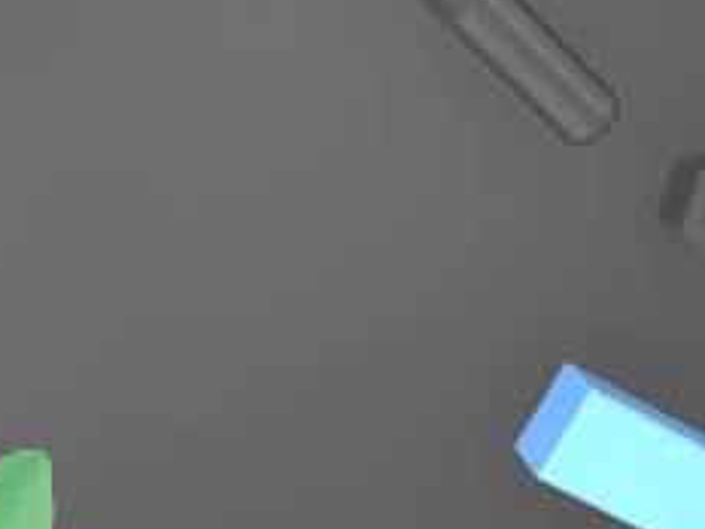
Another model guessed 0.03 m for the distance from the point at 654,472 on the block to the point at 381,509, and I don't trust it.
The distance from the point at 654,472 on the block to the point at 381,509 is 0.09 m.
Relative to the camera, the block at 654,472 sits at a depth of 0.34 m.
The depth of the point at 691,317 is 0.36 m.
